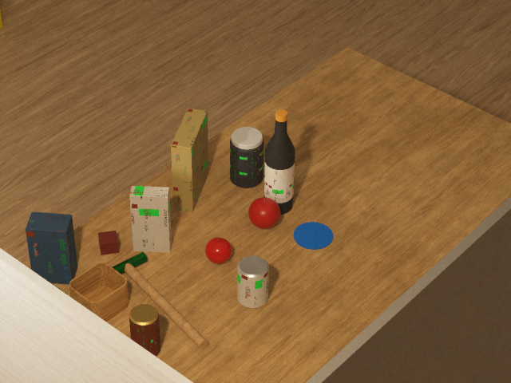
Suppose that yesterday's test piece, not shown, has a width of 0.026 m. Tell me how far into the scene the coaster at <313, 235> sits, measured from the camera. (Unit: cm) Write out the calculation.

Physical size ≈ 9.8 cm
Edges: (294, 235), (332, 235)
Size in the image = 332 - 294 = 38 px
Focal length ≈ 1200 px
Distance from the camera = focal length · physical size / size in the image = 1200 · 9.8 / 38 = 309.5 cm
